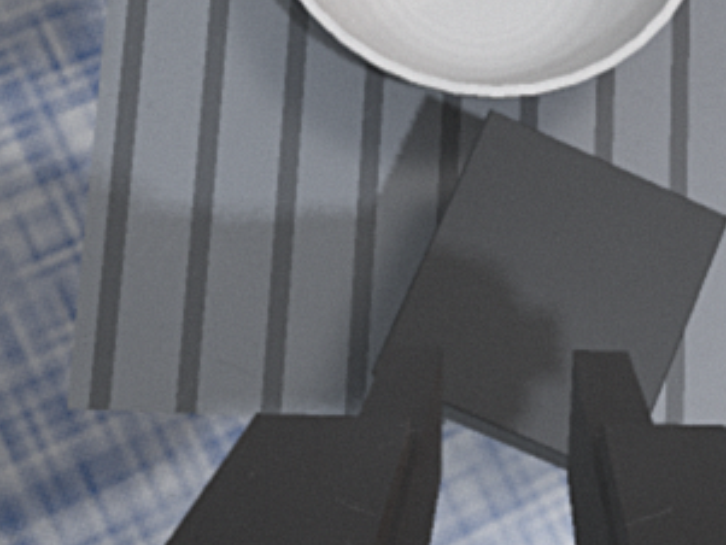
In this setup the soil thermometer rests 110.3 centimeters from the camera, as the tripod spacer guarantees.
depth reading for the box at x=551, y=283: 22.5 centimeters
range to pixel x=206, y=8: 32 centimeters
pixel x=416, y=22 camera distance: 31 centimeters
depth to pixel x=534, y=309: 22.4 centimeters
